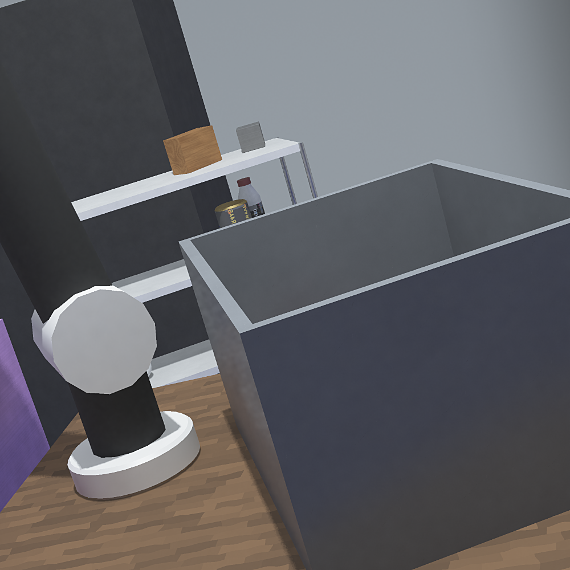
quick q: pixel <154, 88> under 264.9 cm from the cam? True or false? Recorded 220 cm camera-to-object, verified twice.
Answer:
true
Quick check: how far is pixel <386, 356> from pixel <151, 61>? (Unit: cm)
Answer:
174.3 cm
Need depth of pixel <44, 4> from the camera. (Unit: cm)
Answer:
217.8 cm
